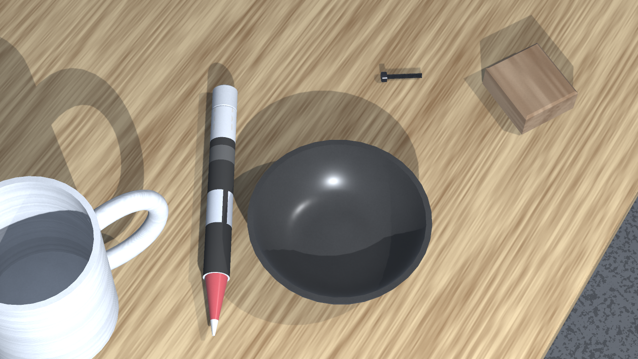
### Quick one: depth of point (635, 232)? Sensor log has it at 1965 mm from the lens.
1965 mm

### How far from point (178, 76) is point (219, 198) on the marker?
124 mm

